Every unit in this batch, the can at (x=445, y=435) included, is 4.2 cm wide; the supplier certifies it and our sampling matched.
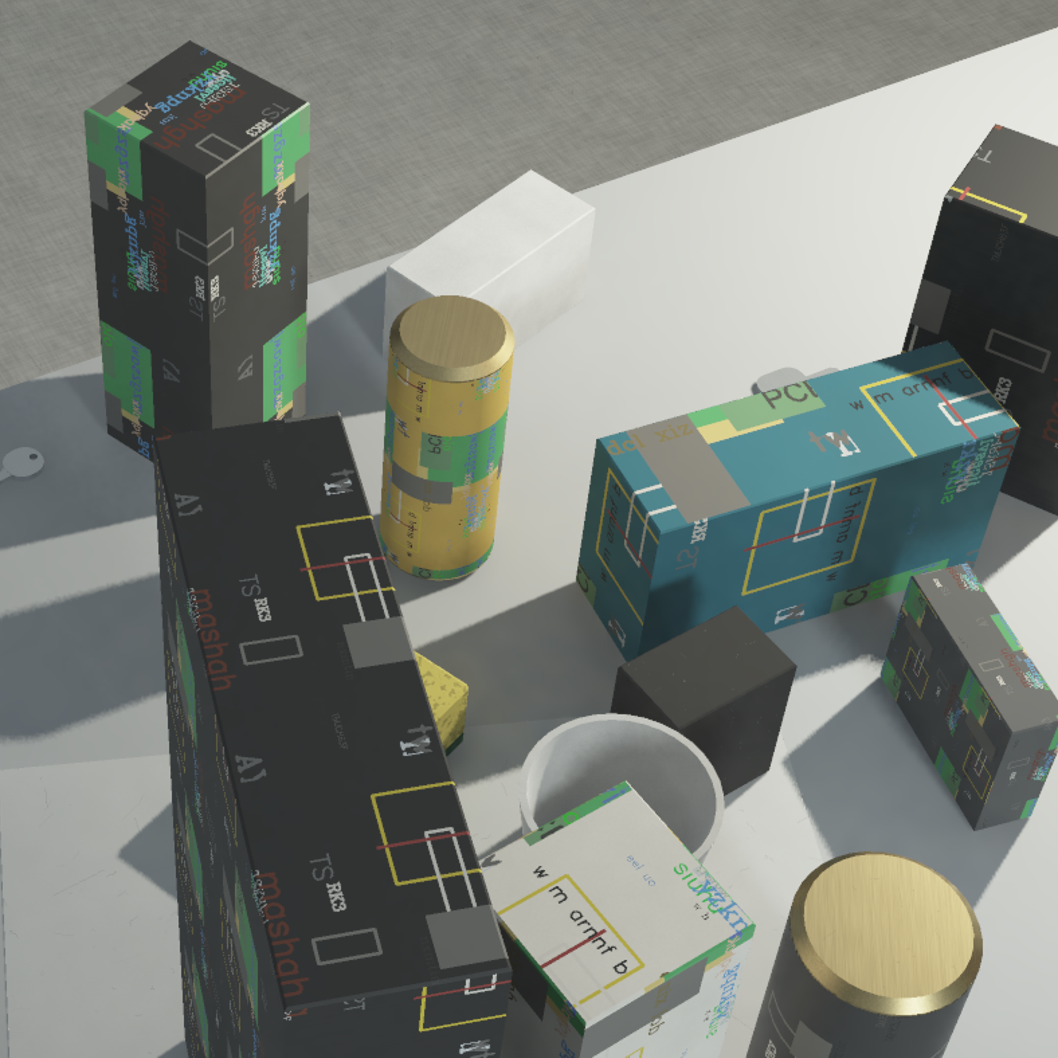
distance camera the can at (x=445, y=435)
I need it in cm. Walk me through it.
Physical size = 4.2 cm (your figure)
Opposite edges: (384, 434), (503, 440)
Apparent size = √((503 - 384)² + (440 - 434)²) = 119 px
Focal length ≈ 2310 px
Depth = focal length · physical size / apparent size = 2310 · 4.2 / 119 = 81.5 cm
